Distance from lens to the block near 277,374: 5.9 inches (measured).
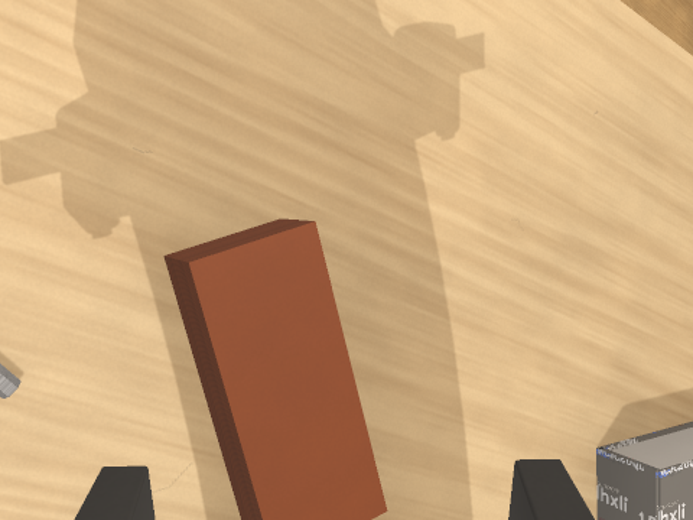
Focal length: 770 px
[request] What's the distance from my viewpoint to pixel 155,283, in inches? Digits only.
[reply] 6.1
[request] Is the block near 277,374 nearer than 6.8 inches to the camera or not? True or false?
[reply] true
